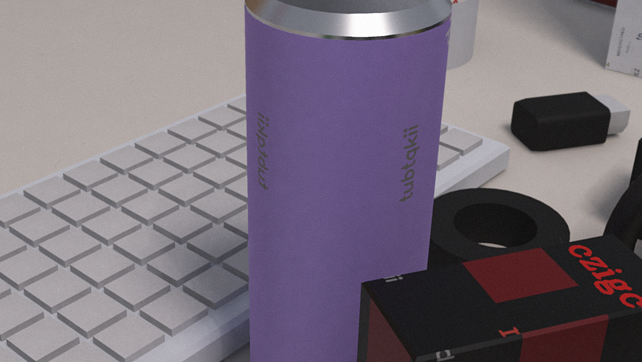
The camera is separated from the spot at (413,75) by 22.5 cm.
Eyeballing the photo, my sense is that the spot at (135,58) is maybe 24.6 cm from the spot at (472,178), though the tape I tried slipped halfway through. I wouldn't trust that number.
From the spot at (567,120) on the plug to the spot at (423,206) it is 21.5 cm.
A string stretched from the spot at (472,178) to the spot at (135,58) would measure 23 cm.
